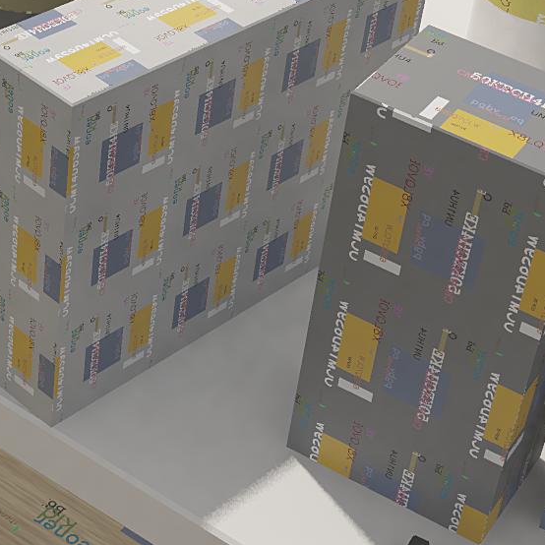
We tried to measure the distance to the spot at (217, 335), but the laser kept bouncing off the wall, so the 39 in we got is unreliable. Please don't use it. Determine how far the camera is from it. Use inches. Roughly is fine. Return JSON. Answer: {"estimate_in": 30}
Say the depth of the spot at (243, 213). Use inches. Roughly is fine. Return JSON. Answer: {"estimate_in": 29}
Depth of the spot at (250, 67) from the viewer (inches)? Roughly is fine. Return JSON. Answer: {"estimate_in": 27}
